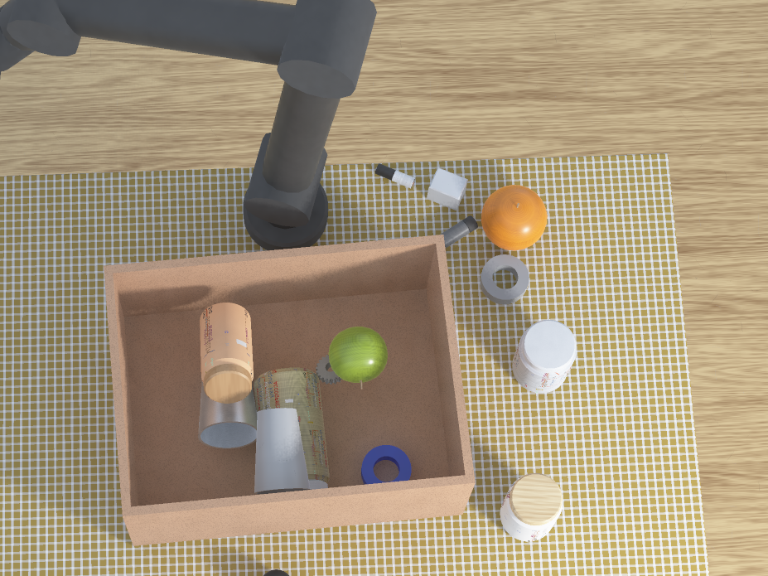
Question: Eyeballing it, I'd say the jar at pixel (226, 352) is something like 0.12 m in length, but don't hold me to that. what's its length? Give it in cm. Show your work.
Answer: Depth ≈ 236.5 cm
Edges: (223, 302), (228, 402)
Apparent size = √((228 - 223)² + (402 - 302)²) = 100 px
Focal length ≈ 2000 px
Real size = depth · apparent size / focal length = 236.5 · 100 / 2000 = 11.8 cm
